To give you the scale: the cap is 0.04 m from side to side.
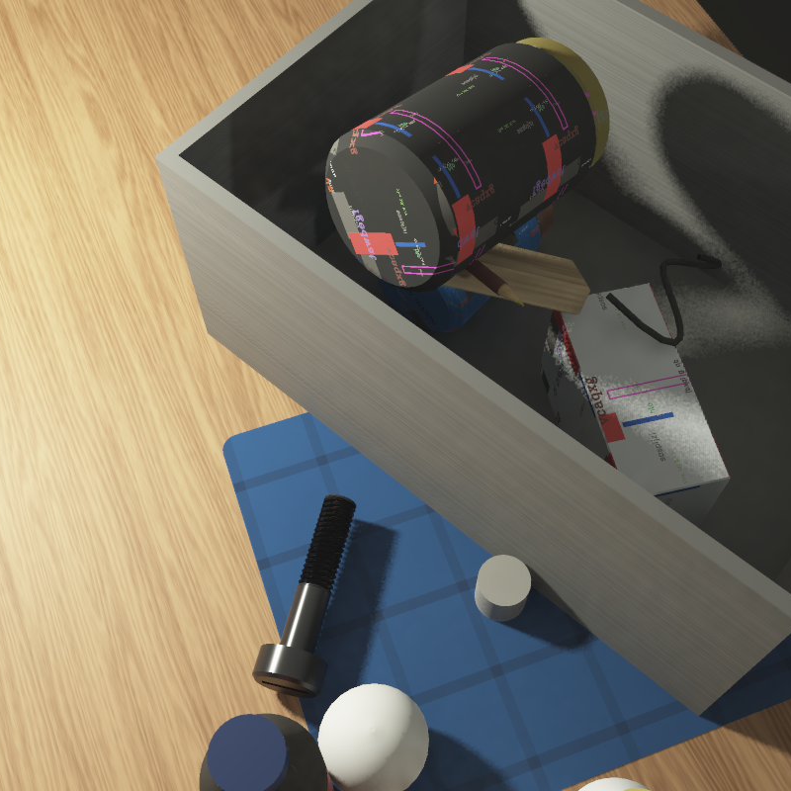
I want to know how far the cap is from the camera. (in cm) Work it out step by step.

Actual span ≈ 4.0 cm, as given
Endpoints: (476, 581), (527, 594)
Apparent span = √((527 − 476)² + (594 − 581)²) = 53 px
Focal length ≈ 1060 px
Depth = focal length × actual span ÷ apparent span = 1060 × 4.0 ÷ 53 = 80.0 cm
